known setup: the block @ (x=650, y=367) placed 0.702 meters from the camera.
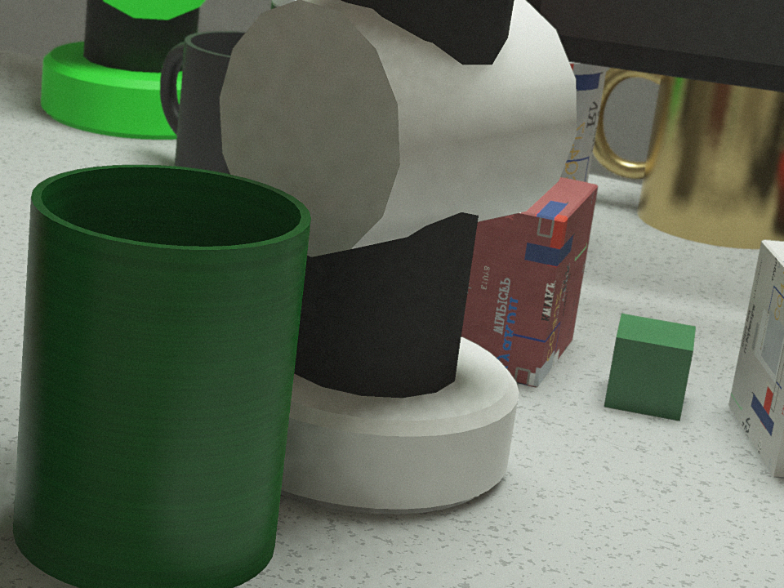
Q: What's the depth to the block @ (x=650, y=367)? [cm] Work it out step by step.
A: Depth = 70.2 cm (your figure)
There's nothing to calculate: the depth is 70.2 cm.
